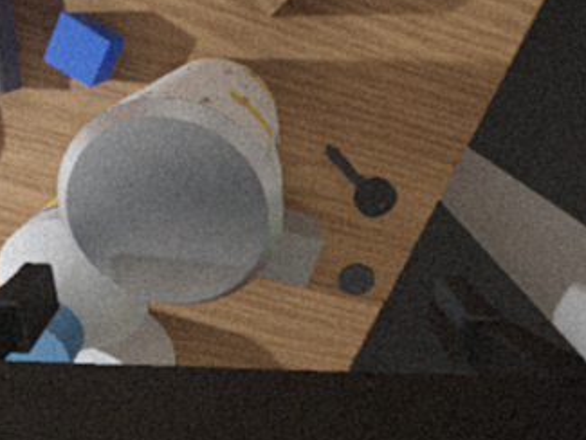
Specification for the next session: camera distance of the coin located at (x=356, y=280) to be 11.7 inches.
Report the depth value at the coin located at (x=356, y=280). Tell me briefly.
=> The camera is separated from the coin located at (x=356, y=280) by 10.8 inches.
